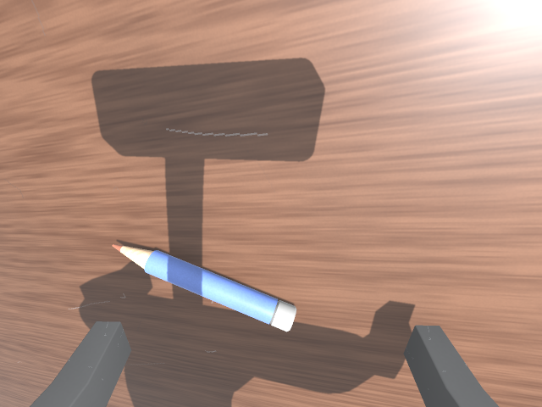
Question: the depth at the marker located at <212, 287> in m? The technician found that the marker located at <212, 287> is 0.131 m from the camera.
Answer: 0.131 m

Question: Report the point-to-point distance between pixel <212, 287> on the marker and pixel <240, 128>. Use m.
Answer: around 0.073 m

